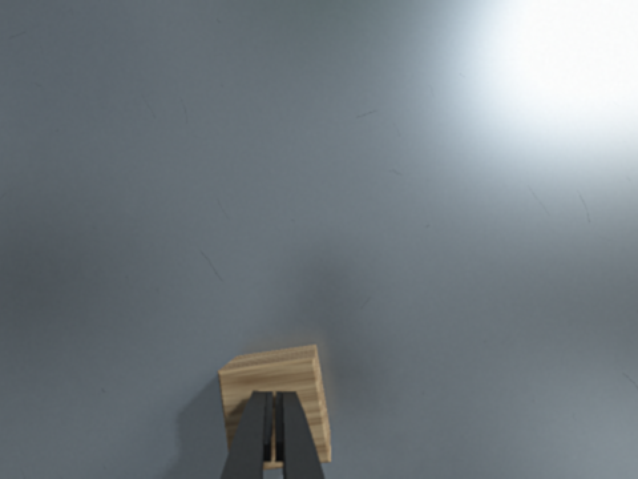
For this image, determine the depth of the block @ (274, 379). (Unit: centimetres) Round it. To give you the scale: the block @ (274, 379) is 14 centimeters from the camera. 14 centimeters.
